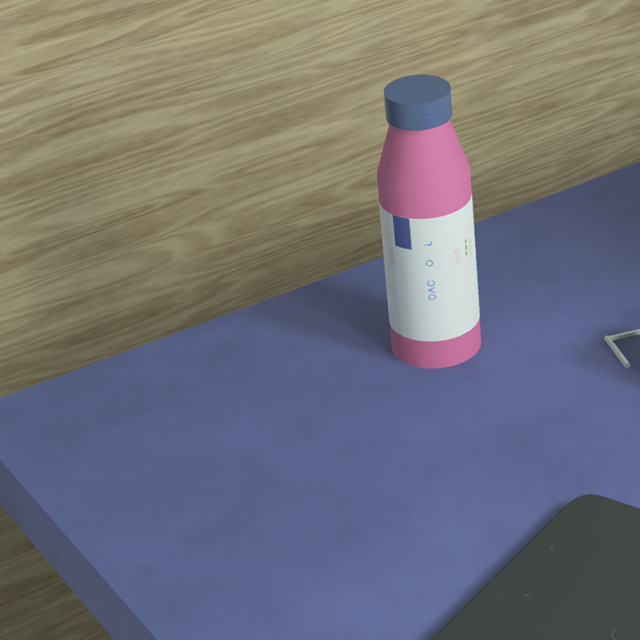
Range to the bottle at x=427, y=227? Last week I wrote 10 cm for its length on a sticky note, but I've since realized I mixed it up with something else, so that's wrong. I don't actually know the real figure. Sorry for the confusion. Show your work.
Actual size ~ 13.9 cm
Edge pixels: (416, 74), (437, 367)
Size in the image = sqrt((437 - 416)**2 + (367 - 74)**2) = 294 px
Focal length ~ 2370 px
Depth = focal length * actual size / size in the image = 2370 * 13.9 / 294 = 112.1 cm
